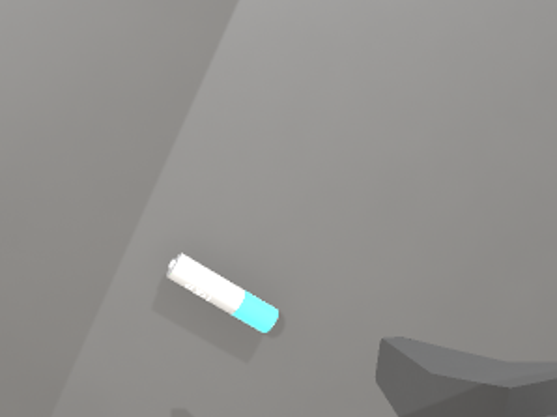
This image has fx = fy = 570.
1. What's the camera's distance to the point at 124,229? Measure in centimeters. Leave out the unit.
20.8
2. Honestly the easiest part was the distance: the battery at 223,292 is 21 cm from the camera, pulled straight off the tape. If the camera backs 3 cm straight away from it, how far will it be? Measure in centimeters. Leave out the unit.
24
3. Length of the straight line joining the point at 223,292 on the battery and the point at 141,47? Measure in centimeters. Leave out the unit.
9.6
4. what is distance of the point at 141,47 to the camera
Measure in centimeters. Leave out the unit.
20
